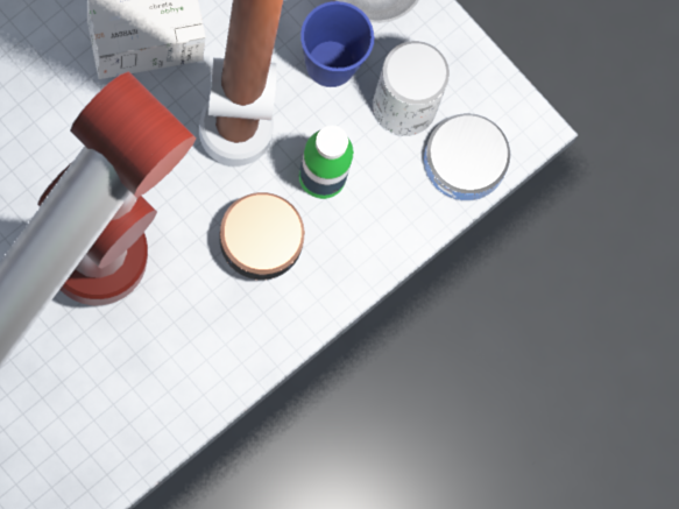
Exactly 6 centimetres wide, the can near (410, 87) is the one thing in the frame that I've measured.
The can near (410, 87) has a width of 6 centimetres.
